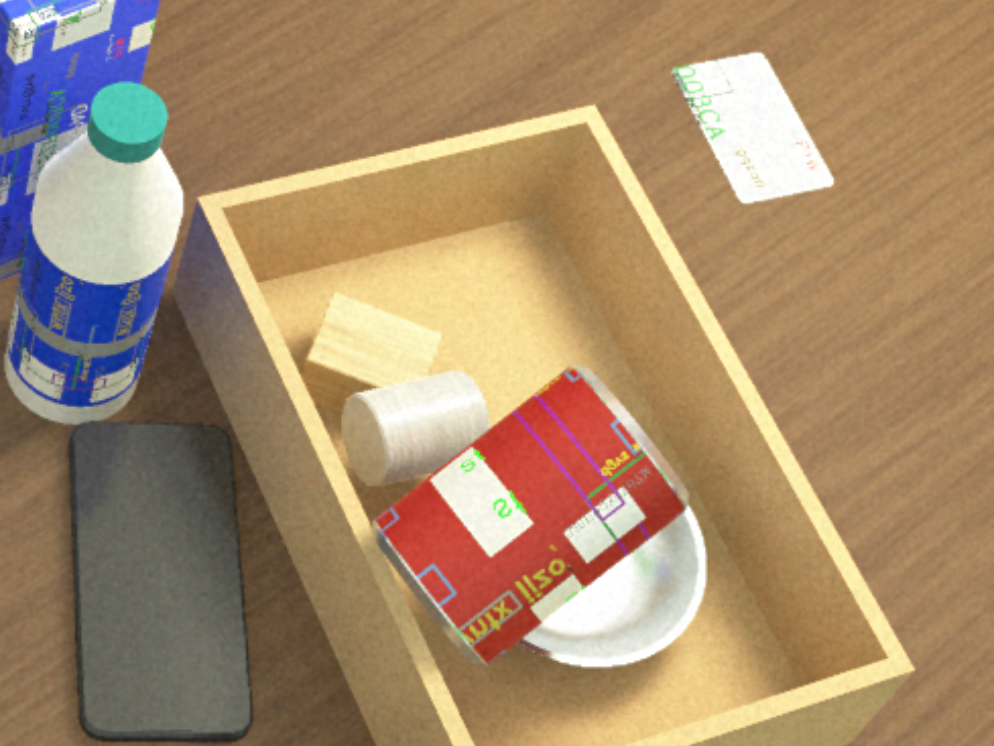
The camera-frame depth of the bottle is 41.6 inches.
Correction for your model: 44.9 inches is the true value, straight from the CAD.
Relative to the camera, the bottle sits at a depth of 44.9 inches.
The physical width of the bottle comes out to 2.5 inches.
